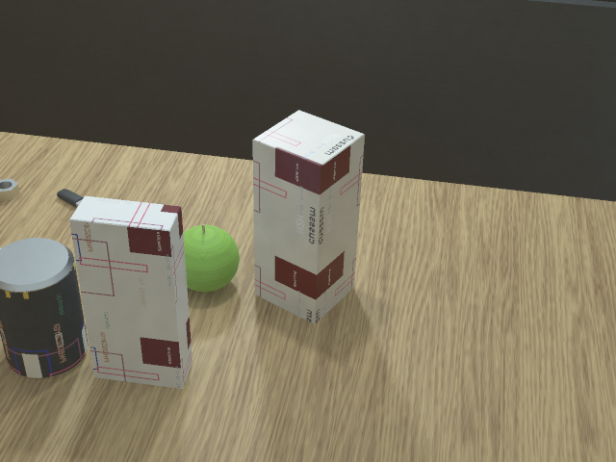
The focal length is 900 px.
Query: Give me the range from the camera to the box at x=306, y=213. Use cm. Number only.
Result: 81
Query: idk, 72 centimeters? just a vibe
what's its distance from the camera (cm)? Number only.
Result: 81
